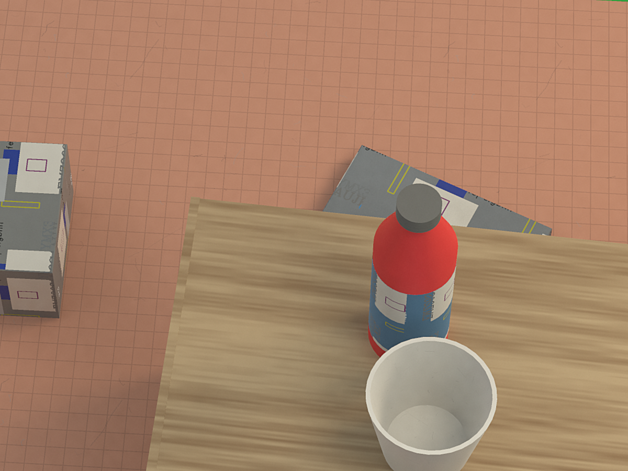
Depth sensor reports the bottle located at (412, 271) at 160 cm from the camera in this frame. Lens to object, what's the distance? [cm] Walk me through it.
Distance = 160.0 cm (from the question)
No estimate is needed, so the answer is 160.0 cm.
